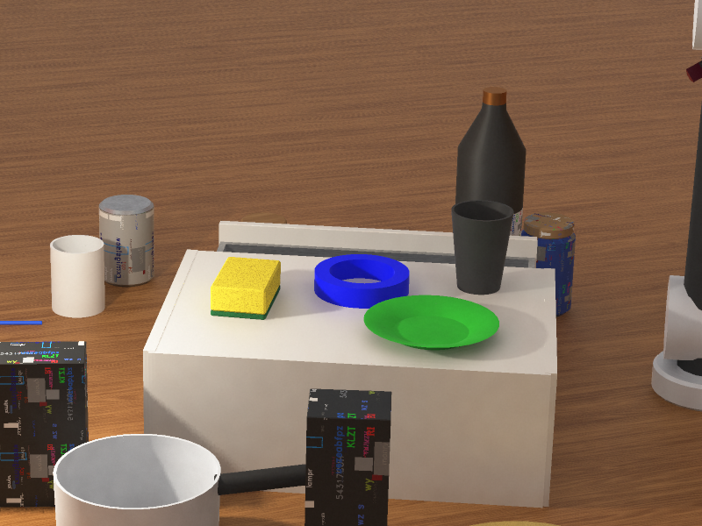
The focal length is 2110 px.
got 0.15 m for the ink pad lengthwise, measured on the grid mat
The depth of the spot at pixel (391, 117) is 3.62 m.
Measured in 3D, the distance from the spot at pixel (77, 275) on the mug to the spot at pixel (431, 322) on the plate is 0.59 m.
